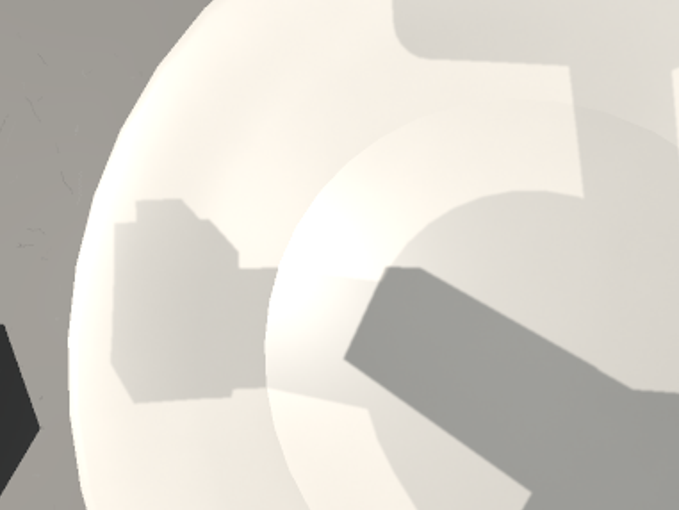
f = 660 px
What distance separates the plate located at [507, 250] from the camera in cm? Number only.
13
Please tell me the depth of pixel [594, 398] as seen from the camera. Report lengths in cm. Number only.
12.4
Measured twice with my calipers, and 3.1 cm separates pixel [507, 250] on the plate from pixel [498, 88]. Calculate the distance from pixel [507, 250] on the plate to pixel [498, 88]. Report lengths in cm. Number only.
3.1
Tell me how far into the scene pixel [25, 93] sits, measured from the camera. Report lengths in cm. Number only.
18.1
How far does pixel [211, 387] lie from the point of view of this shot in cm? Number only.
14.8
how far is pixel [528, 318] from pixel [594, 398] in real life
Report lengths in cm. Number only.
1.8
